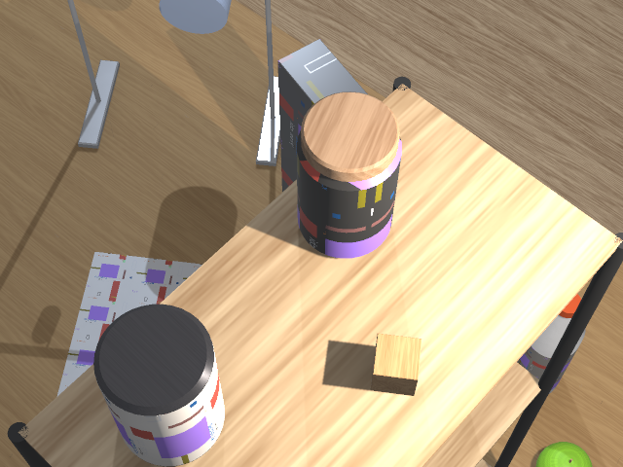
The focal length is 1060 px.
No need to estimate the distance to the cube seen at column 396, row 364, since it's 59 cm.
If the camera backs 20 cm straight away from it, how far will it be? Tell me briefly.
Going by the figure you gave, it's 79 cm.
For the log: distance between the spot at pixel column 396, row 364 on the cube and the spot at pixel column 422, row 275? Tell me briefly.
It comes to 8 cm.
